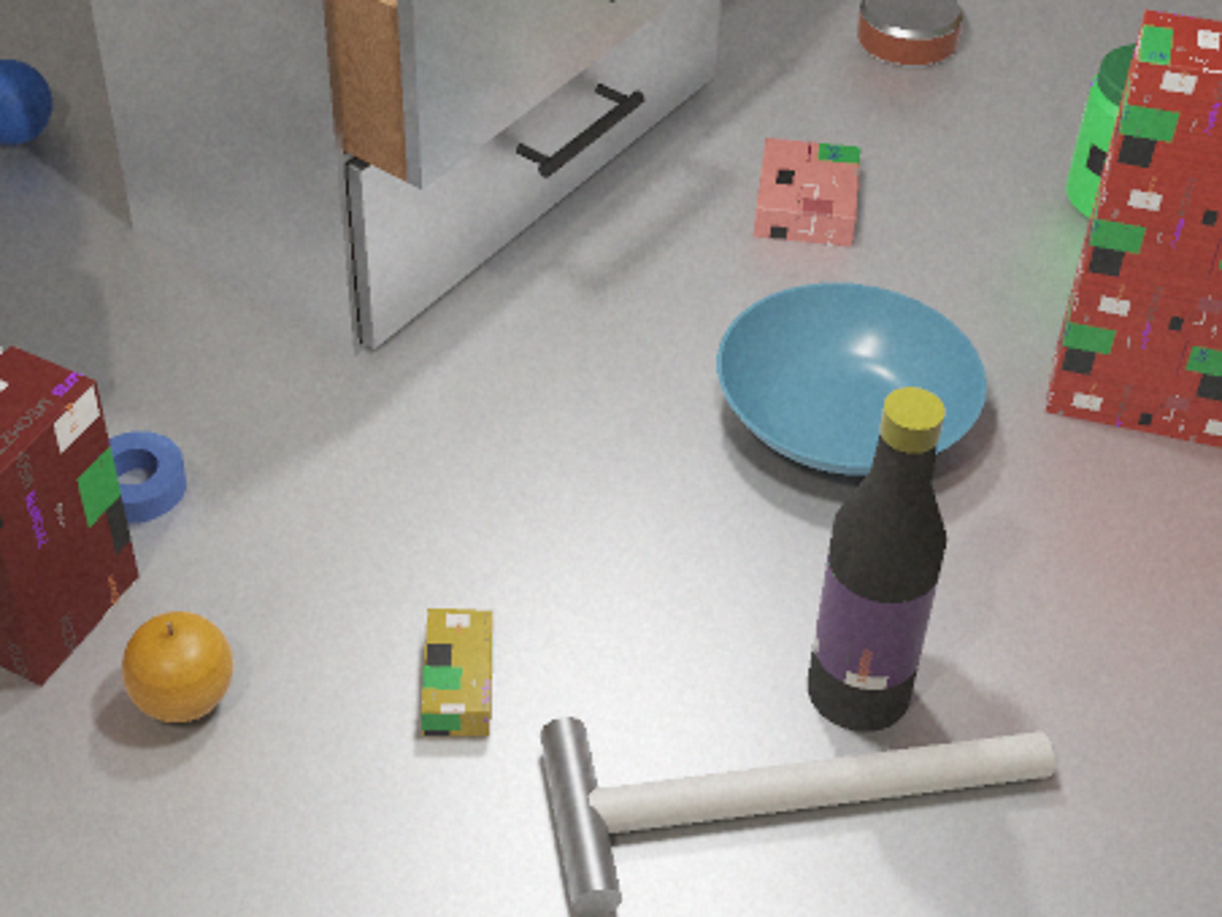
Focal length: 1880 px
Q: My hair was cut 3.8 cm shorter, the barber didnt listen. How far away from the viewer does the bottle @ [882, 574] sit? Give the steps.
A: Actual size ≈ 5.7 cm
Edges: (831, 549), (940, 569)
Size in pixels = √((940 − 831)² + (569 − 549)²) = 111 px
Distance from the camera = focal length × actual size / size in pixels = 1880 × 5.7 / 111 = 96.5 cm
